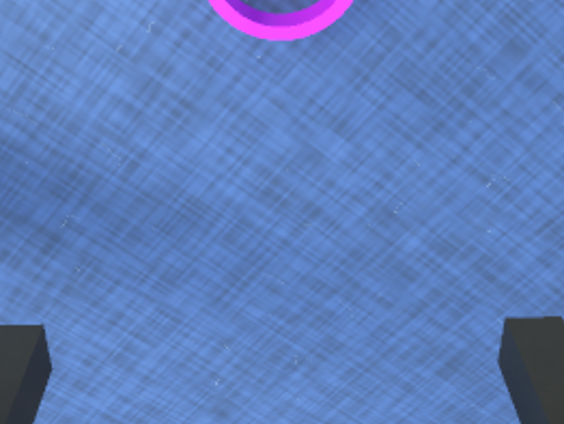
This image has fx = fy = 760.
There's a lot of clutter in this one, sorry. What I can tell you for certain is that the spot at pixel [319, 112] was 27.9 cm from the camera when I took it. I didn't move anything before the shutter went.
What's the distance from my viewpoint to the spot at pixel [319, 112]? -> 27.9 cm
